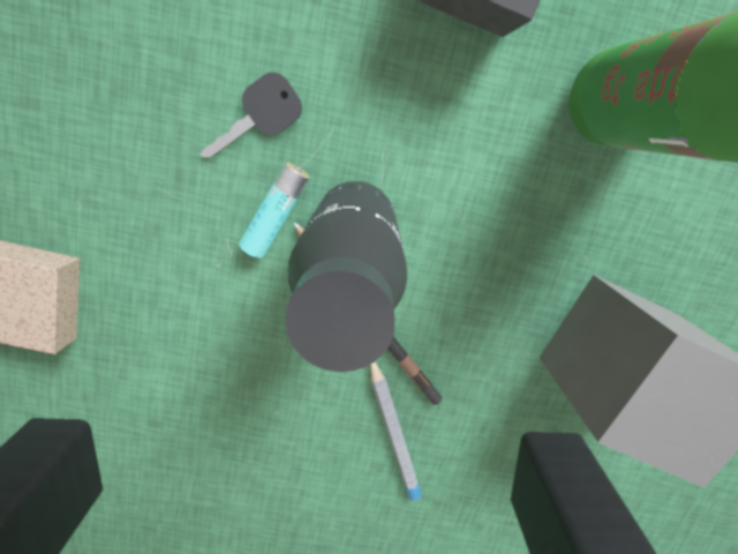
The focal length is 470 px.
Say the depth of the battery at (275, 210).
0.239 meters.
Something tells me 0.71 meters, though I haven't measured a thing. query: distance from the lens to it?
Somewhere near 0.239 meters.
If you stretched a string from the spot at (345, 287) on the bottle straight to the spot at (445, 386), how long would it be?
I get 0.181 meters.
